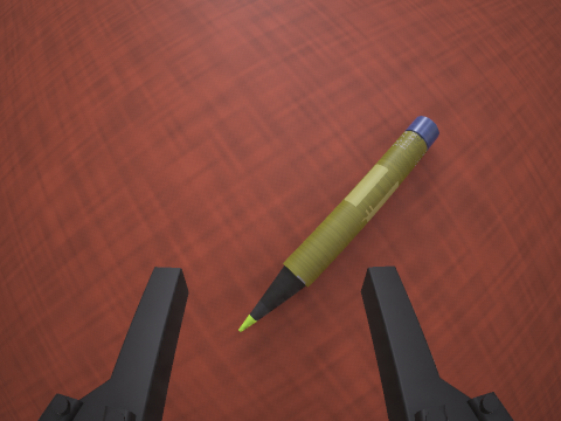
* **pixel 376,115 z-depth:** 0.153 meters.
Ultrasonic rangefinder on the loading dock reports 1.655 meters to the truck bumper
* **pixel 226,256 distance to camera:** 0.14 meters.
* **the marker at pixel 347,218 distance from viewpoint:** 0.129 meters.
